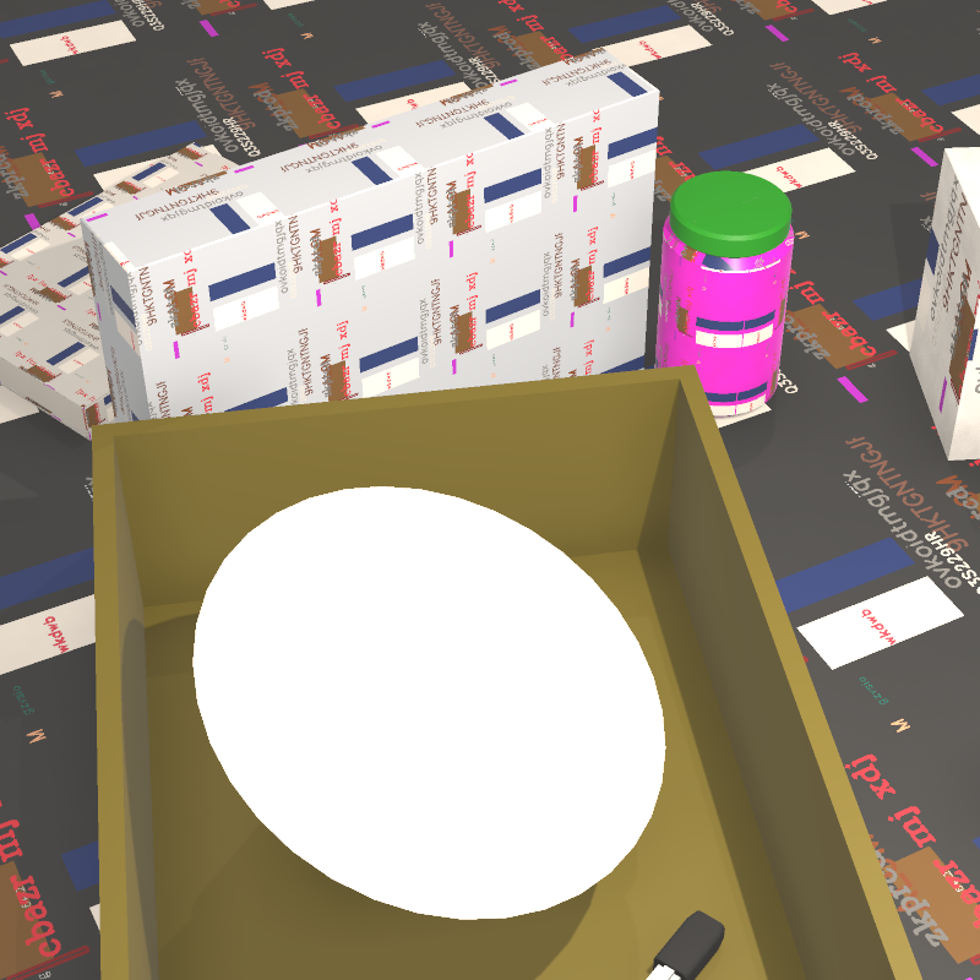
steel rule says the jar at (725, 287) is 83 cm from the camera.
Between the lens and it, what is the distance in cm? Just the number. 83
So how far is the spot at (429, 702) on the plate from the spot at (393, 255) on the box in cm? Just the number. 20.3
